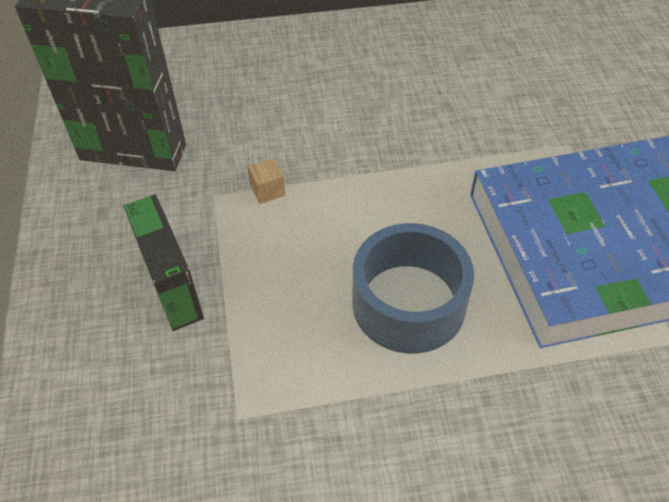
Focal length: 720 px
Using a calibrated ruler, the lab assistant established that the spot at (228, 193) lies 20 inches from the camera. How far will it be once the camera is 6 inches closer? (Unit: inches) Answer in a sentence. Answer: That would be 14 inches.
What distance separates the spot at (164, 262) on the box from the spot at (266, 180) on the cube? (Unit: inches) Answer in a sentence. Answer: It comes to 4.3 inches.
